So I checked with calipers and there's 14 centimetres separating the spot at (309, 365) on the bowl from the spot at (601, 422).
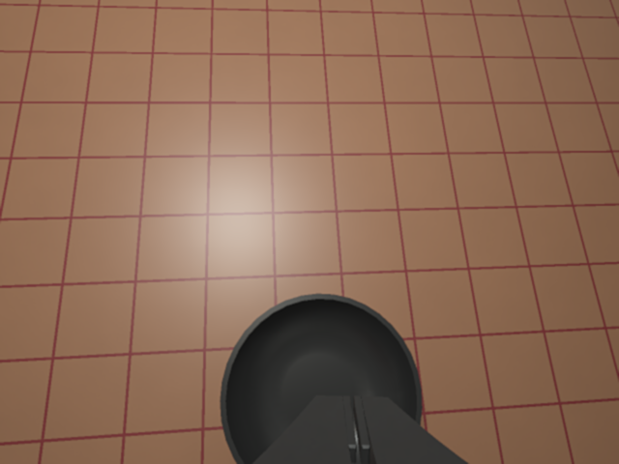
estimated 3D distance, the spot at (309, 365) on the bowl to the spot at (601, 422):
14 centimetres
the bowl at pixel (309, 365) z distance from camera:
18 centimetres
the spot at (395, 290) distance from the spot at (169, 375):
11 centimetres
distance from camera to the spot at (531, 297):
20 centimetres
